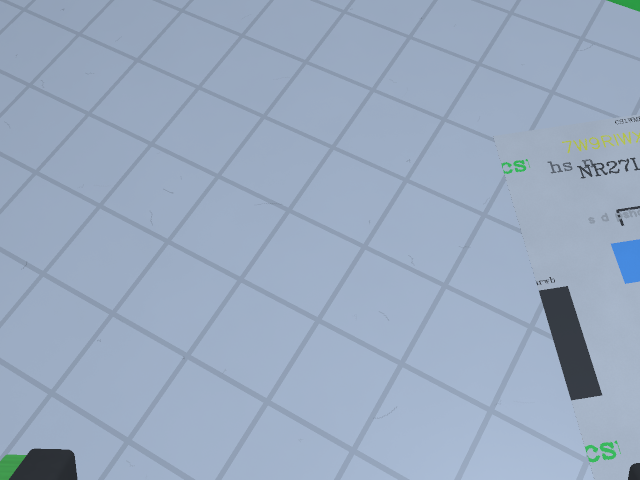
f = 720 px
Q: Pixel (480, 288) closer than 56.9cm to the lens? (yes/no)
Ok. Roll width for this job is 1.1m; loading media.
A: Yes
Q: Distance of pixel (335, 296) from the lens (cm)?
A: 45.7cm
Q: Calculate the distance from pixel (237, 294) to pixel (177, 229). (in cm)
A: 6.6cm
